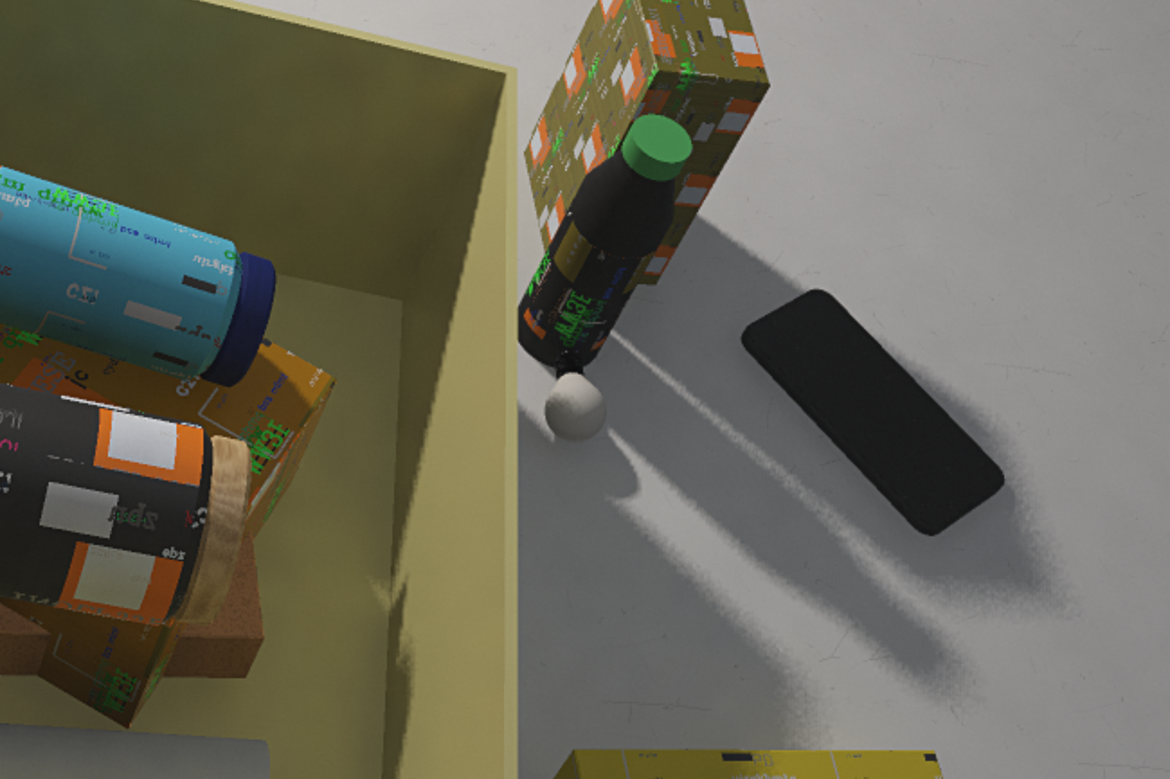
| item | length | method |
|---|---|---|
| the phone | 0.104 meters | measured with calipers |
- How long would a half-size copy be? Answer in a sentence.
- It works out to 0.052 meters.
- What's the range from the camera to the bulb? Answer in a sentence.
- The bulb is at a depth of 0.821 meters.
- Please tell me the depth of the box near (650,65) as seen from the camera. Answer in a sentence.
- The range from the camera to the box near (650,65) is 0.812 meters.
